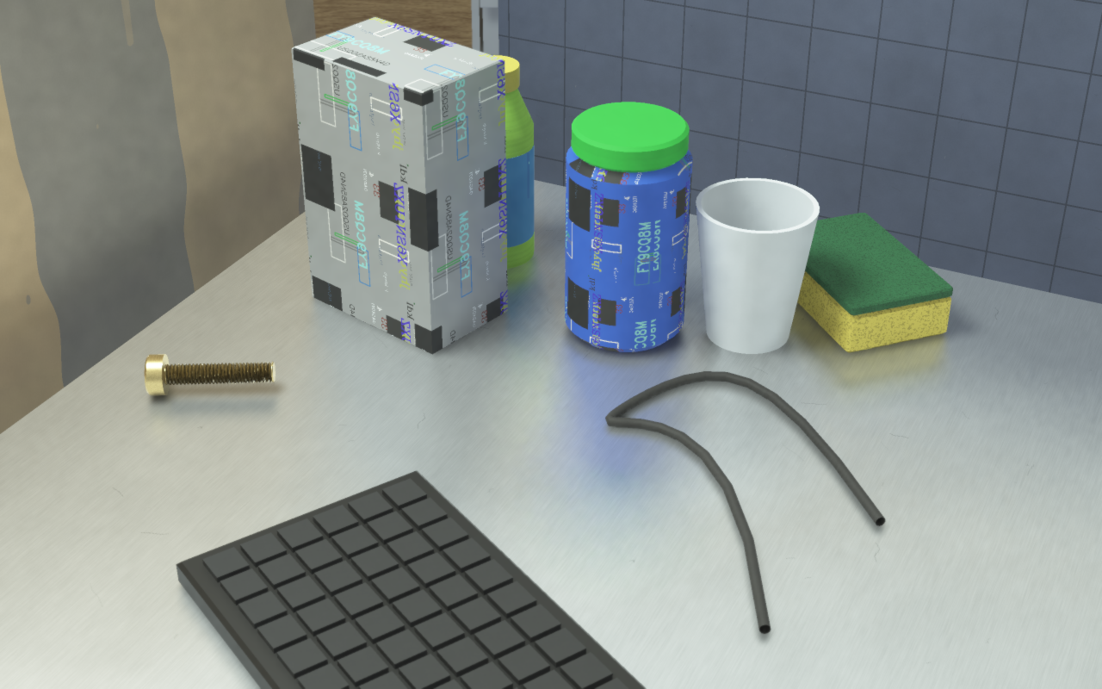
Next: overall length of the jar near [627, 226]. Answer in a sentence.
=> Along its longest axis, the jar near [627, 226] measures 14.1cm.
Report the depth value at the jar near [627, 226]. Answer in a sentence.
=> The camera is separated from the jar near [627, 226] by 88.3cm.
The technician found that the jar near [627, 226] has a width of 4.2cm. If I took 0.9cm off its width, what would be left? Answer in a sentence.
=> That comes to 3.3cm.
